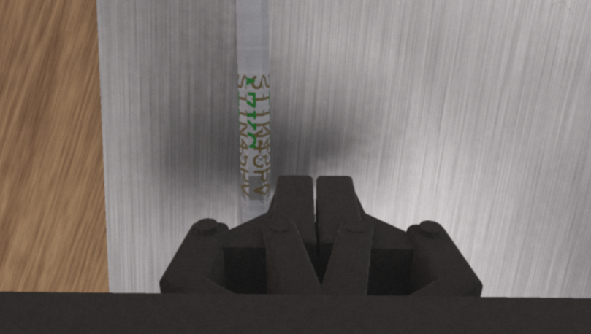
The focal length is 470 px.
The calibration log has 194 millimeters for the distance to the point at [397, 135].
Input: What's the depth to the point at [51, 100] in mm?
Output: about 176 millimeters
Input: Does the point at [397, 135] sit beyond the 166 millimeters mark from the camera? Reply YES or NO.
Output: YES
